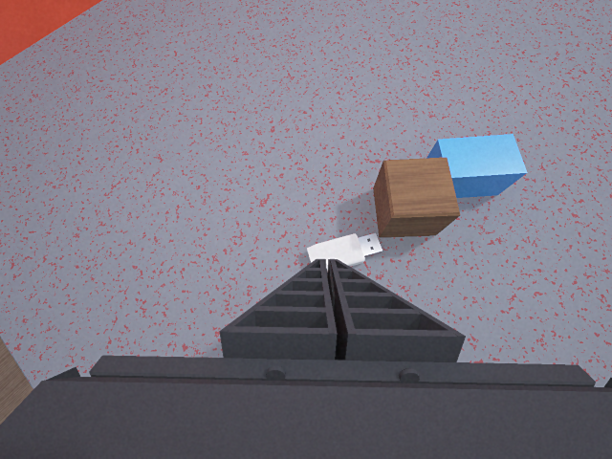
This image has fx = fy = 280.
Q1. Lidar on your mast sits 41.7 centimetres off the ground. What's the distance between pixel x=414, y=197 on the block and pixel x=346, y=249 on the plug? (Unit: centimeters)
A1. Somewhere around 4.7 centimeters.

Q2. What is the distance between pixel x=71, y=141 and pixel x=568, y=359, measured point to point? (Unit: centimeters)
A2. approx 35.1 centimeters

